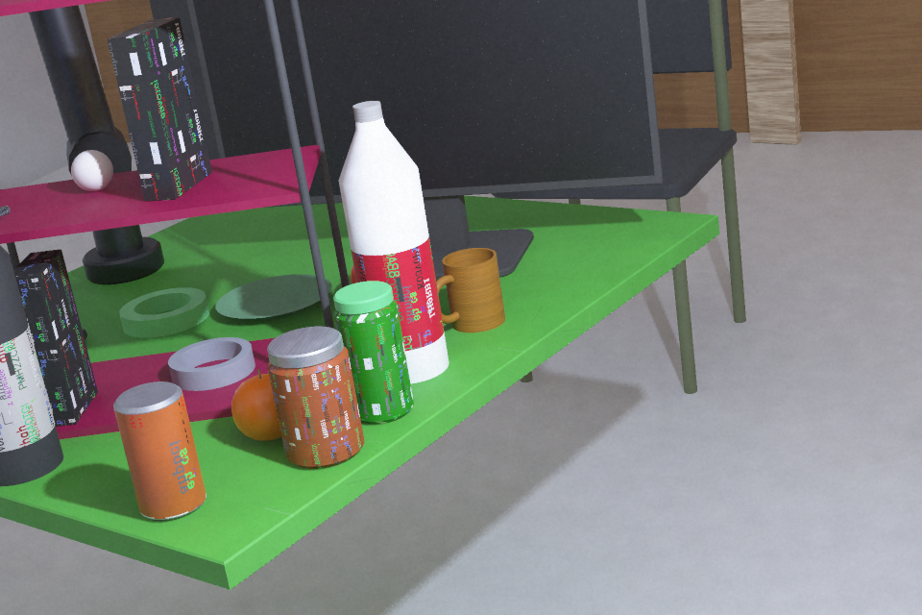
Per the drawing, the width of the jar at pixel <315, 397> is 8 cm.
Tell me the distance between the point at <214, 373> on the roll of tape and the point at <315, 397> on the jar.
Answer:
Roughly 27 cm
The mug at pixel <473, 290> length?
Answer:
Roughly 11 cm
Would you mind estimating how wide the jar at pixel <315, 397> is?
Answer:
8 cm
